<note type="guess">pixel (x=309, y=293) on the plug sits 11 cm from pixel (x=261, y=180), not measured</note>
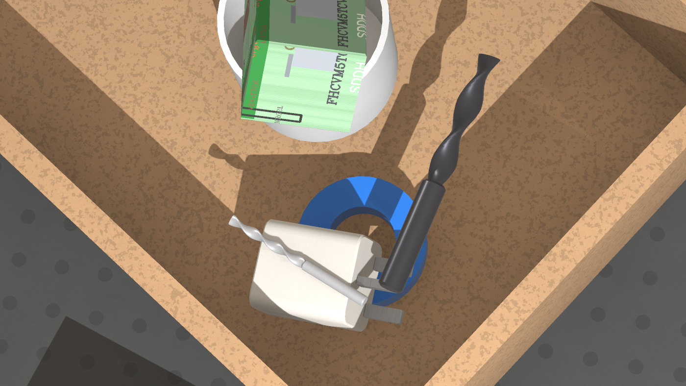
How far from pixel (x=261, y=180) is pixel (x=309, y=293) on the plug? Roughly 9 cm.
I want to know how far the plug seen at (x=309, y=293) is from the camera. Somewhere near 106.3 cm.
